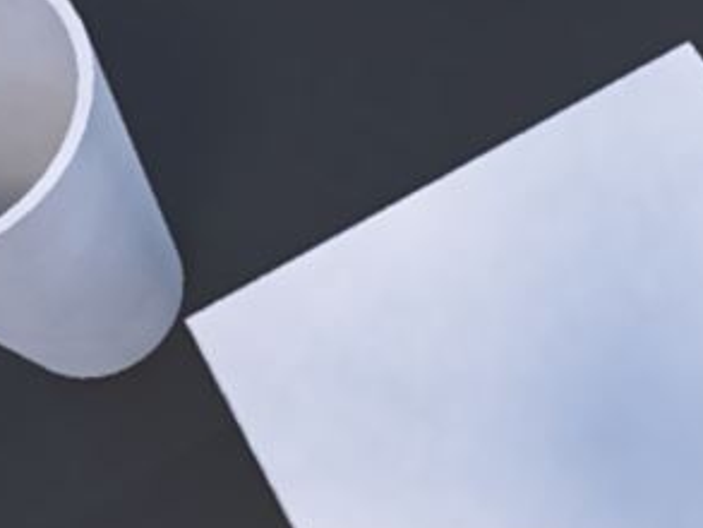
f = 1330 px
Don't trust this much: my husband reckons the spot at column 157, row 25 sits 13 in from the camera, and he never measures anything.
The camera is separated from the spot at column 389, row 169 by 15 in.
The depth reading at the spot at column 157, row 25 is 16 in.
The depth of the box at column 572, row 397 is 10 in.
